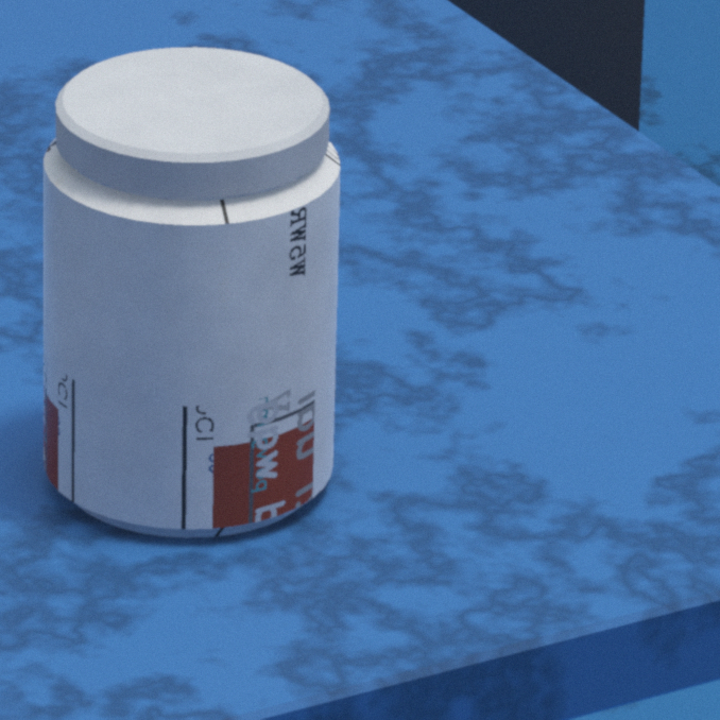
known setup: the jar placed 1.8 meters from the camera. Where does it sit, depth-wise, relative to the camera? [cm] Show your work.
Distance = 180.0 cm (from the question)
No estimate is needed, so the answer is 180.0 cm.
